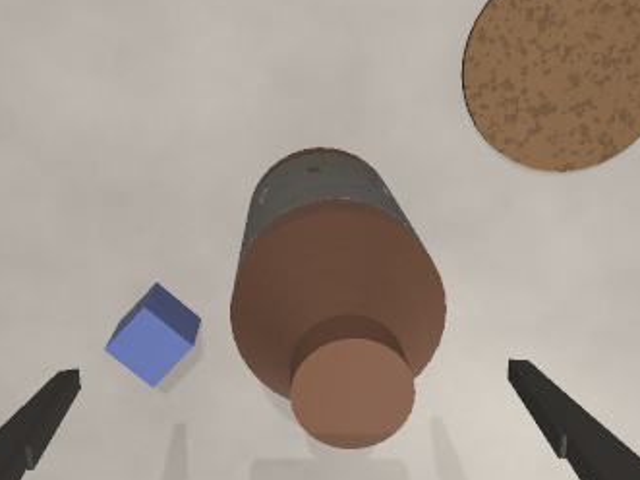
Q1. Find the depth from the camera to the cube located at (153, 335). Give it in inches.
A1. 11 inches.

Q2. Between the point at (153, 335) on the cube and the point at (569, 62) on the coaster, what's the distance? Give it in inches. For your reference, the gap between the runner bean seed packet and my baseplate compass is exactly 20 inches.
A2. 8 inches.

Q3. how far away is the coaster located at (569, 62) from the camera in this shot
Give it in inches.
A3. 11 inches.

